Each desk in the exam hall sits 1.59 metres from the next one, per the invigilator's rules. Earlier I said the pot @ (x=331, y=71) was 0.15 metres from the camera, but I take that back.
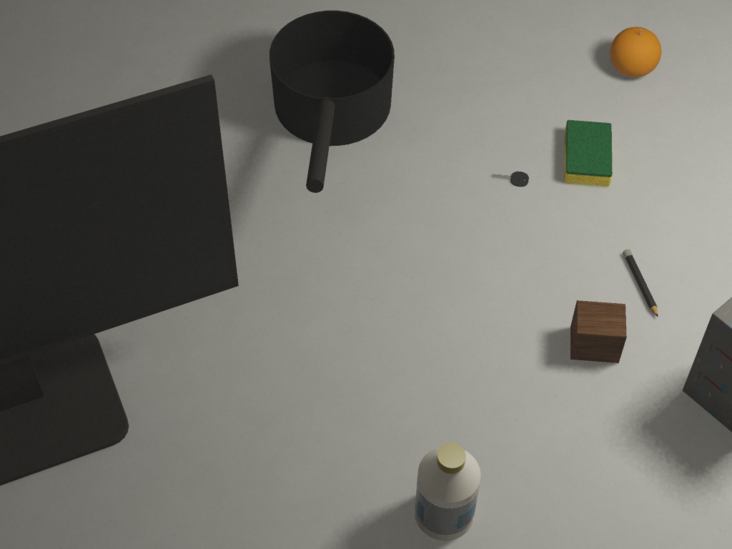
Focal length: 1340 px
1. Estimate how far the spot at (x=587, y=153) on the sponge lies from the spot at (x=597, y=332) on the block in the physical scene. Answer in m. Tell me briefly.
I get 0.31 metres.
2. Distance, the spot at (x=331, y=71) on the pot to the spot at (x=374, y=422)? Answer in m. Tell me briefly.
Around 0.58 metres, point to point.
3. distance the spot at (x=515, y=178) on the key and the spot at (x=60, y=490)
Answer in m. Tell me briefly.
My estimate is 0.72 metres.
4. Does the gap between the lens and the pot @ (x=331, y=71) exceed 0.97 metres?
Yes
